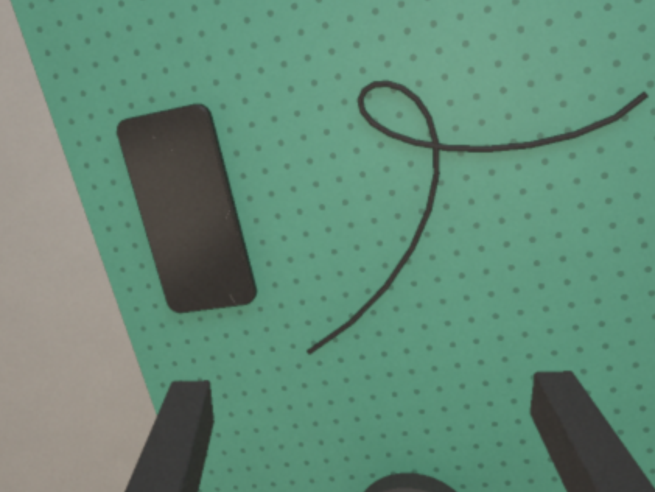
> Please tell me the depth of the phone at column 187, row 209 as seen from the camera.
The distance between the lens and the phone at column 187, row 209 is 444 millimeters.
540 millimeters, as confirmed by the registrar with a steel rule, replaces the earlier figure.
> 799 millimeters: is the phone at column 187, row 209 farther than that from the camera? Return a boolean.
false
